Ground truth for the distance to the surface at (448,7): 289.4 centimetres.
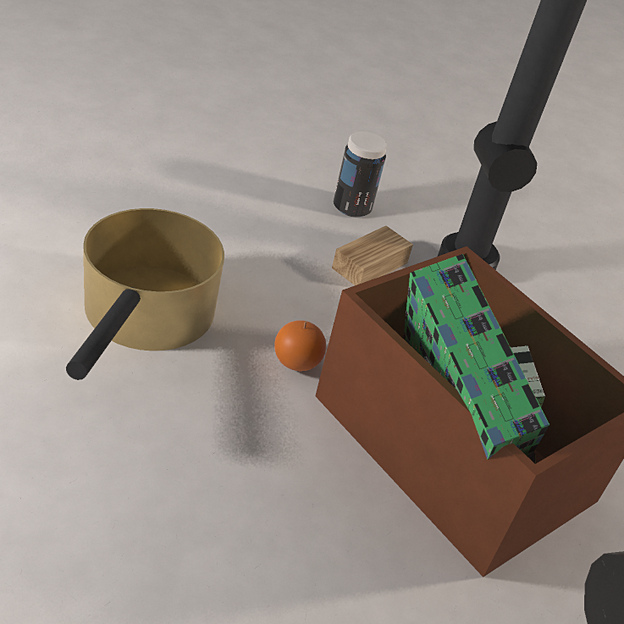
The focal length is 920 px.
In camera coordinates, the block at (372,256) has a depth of 173.7 centimetres.
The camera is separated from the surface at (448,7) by 289.4 centimetres.
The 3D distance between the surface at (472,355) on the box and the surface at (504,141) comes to 57.3 centimetres.
